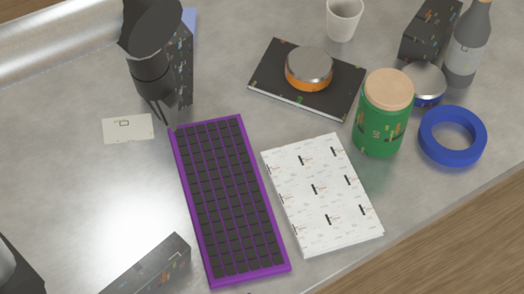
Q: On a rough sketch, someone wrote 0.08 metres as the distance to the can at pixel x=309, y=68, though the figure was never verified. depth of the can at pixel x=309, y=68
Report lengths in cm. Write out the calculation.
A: Physical span ~ 8.2 cm
Opposite edges: (285, 64), (332, 72)
Span in the image = sqrt((332 - 285)**2 + (72 - 64)**2) = 48 px
Focal length ~ 940 px
Distance = focal length * physical span / span in the image = 940 * 8.2 / 48 = 160.6 cm
